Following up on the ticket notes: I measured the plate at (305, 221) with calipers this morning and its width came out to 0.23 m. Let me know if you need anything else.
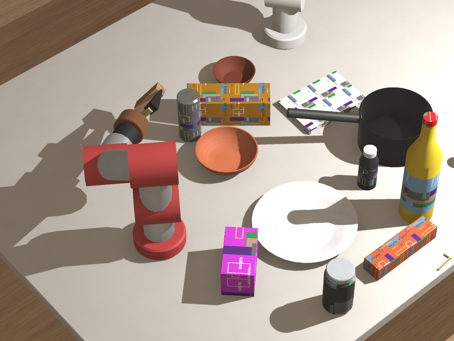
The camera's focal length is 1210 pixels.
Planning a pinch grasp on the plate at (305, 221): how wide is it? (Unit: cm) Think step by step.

Real size ≈ 23.0 cm, as given
So the width is 23.0 cm.
